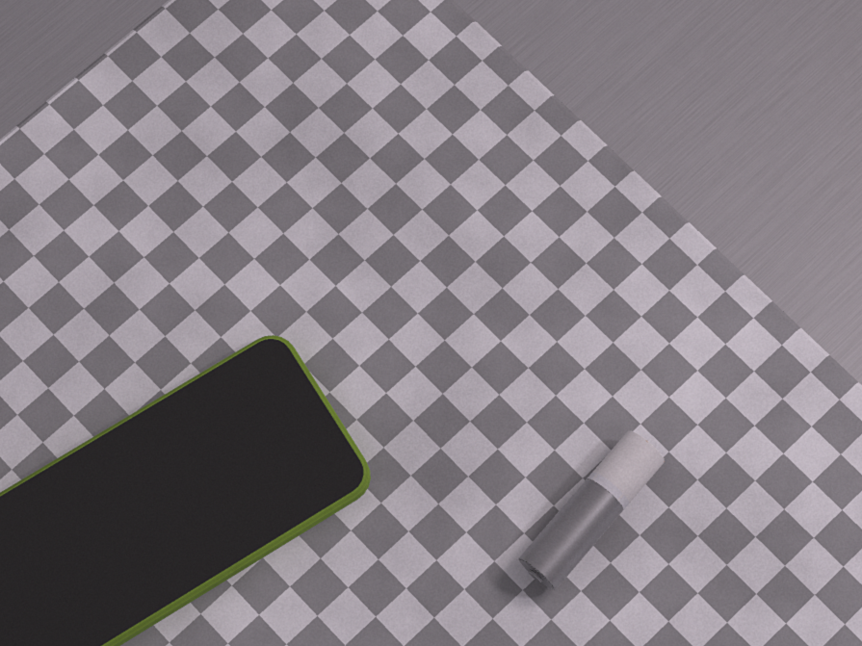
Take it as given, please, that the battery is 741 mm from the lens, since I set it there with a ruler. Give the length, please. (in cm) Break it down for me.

Depth = 74.1 cm, as given
Opposite edges: (533, 578), (648, 443)
Apparent span = √((648 − 533)² + (578 − 443)²) = 177 px
Focal length ≈ 1980 px
Physical span = depth × apparent span / focal length = 74.1 × 177 / 1980 = 6.6 cm
